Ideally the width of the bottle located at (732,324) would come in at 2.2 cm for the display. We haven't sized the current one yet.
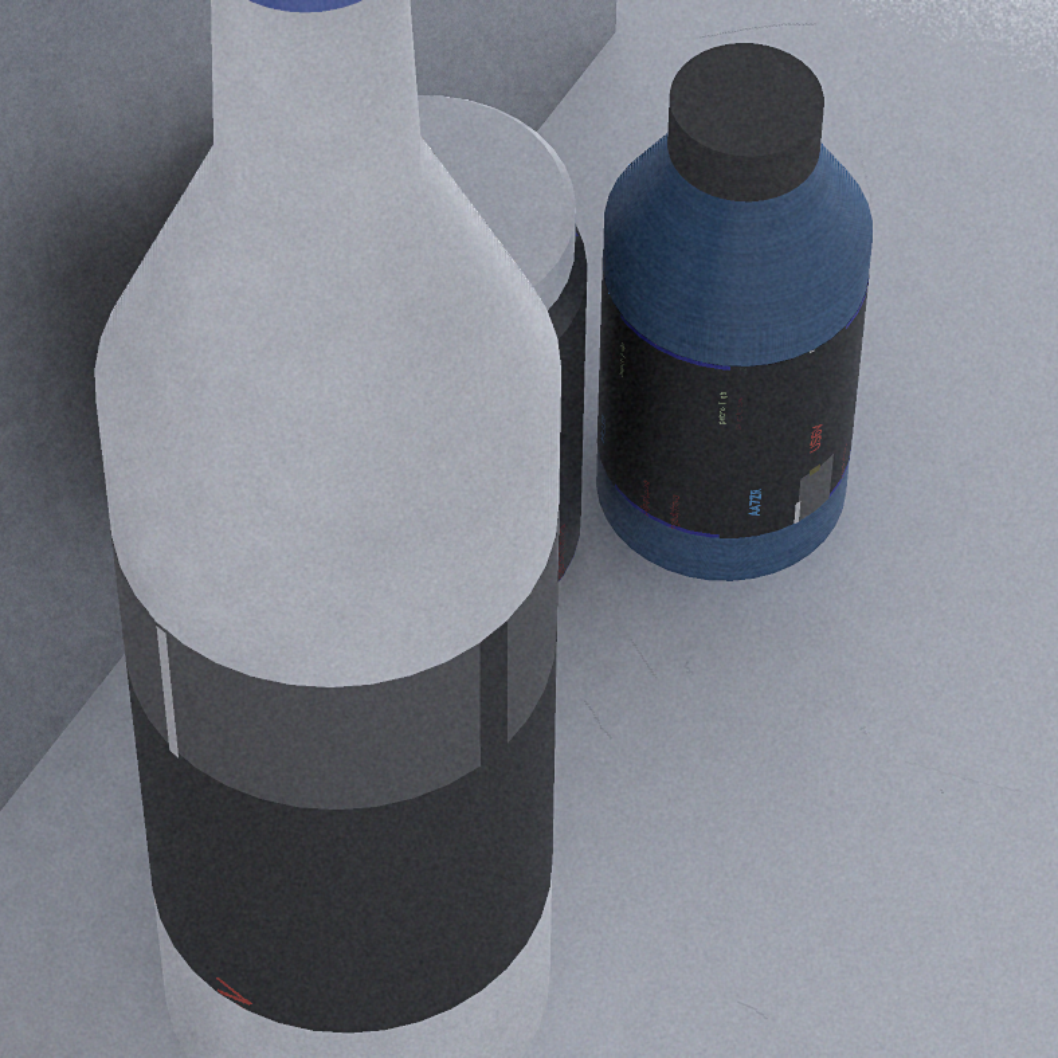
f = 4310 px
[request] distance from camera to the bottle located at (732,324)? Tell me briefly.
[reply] I'd estimate 84.5 cm.
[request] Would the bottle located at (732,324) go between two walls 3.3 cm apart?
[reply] Nope
